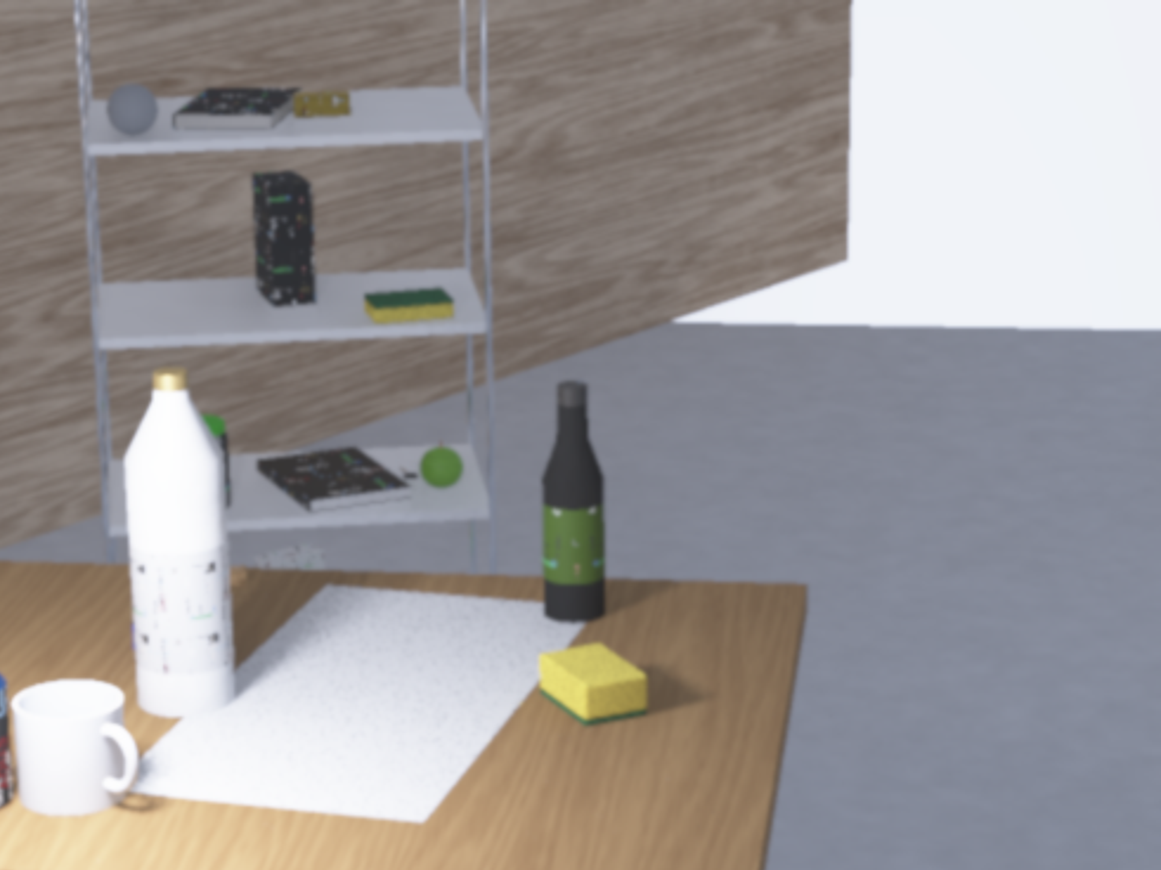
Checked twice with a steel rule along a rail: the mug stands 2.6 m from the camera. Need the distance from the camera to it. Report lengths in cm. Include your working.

Depth ≈ 260.0 cm (from the question)
So the depth is 260.0 cm.
